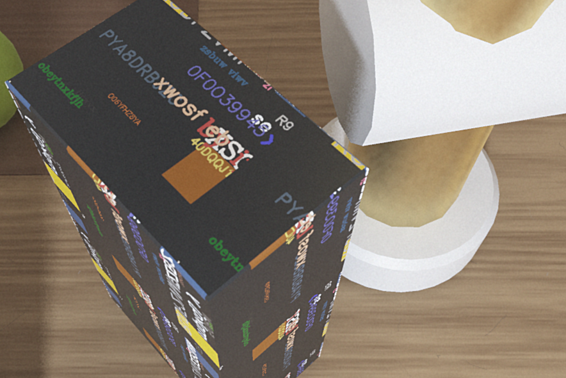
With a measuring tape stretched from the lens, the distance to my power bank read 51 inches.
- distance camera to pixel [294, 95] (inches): 17
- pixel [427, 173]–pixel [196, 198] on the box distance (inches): 5.7
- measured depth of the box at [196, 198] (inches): 7.4
